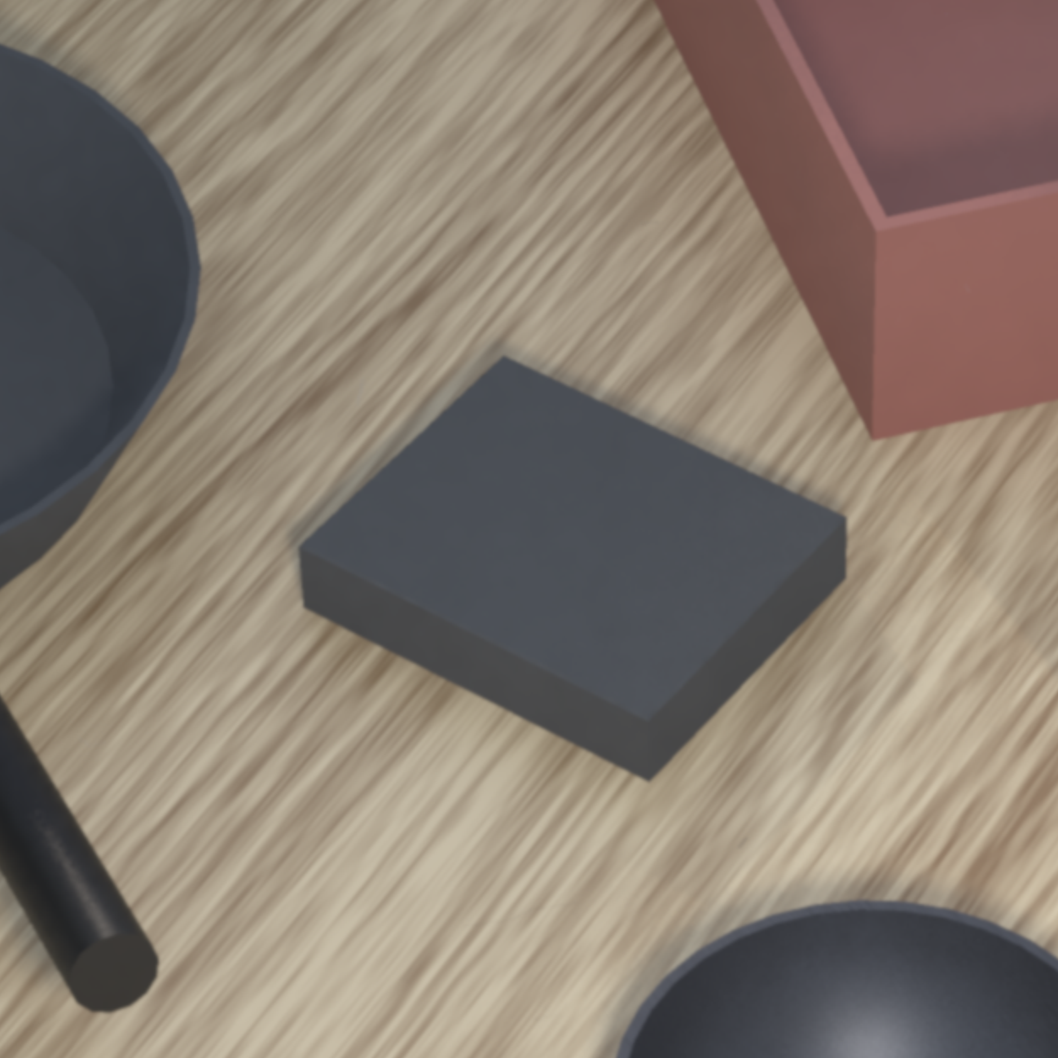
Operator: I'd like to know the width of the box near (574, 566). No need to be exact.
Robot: 0.1 meters.
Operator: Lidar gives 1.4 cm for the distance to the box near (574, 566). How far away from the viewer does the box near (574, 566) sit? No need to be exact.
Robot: About 1.4 meters, going by the photo. Is 1.4 cm a typo?
